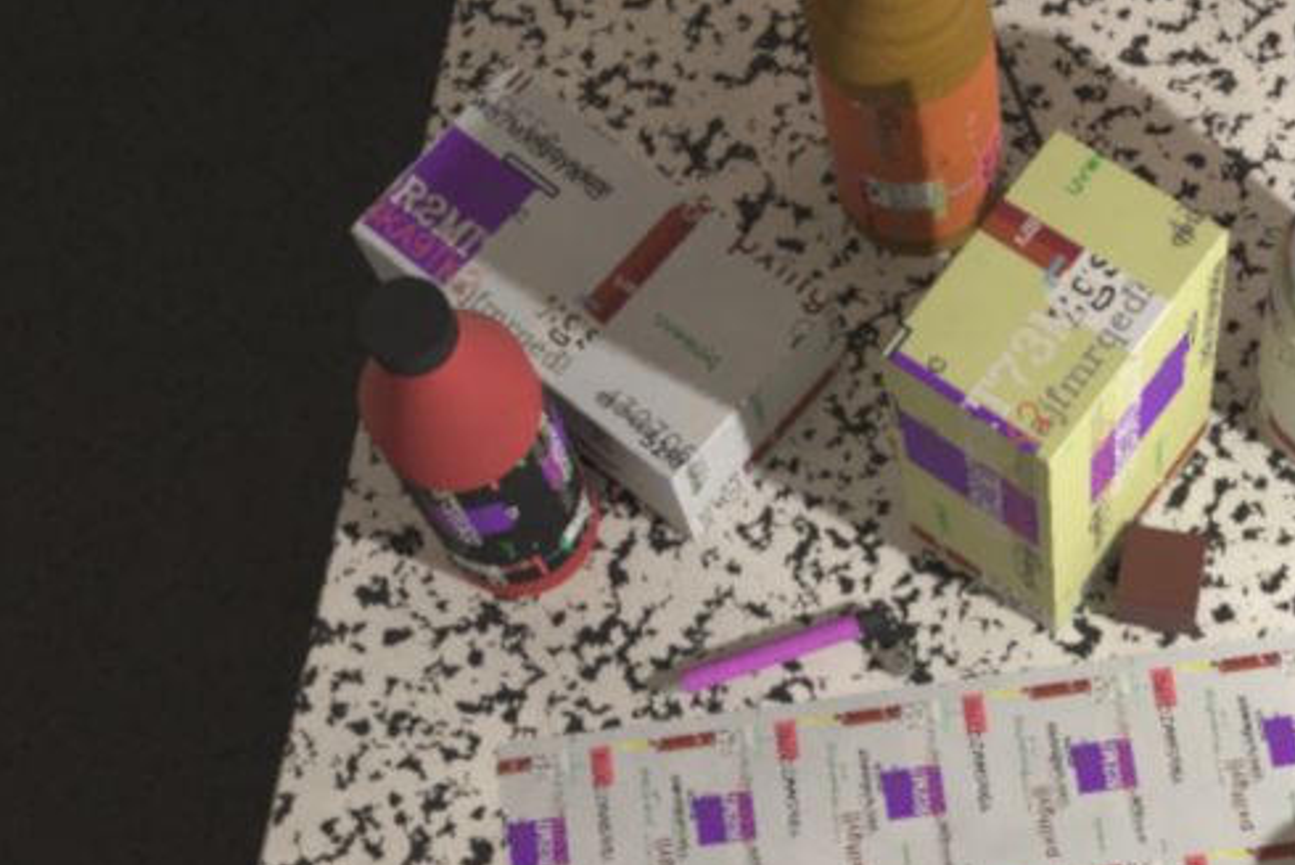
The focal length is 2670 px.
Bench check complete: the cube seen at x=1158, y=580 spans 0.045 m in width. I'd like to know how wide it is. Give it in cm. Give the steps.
Real size ≈ 4.5 cm (as stated)
So the width is 4.5 cm.
